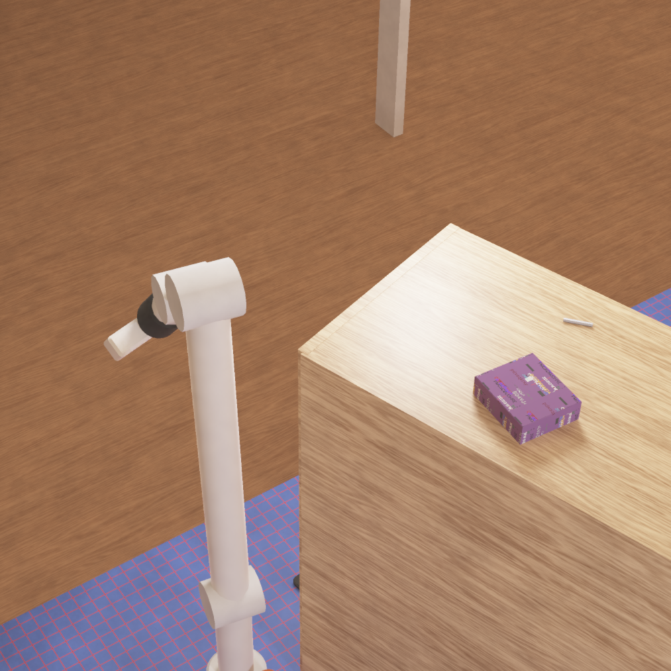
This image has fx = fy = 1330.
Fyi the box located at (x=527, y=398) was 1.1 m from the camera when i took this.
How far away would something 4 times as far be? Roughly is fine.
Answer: 4.4 m
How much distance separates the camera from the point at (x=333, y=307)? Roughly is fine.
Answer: 2.8 m
